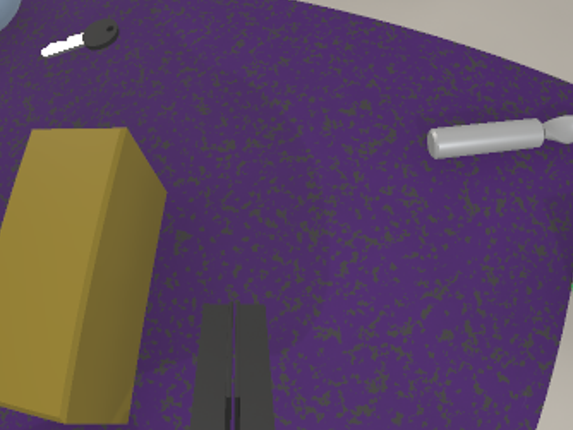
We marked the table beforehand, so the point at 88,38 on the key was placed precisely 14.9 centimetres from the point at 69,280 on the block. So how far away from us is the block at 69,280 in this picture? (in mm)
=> about 121 mm
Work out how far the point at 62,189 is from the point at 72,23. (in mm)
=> about 143 mm
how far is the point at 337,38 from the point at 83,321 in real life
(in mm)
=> about 161 mm
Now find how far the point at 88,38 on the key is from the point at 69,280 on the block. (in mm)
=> 149 mm
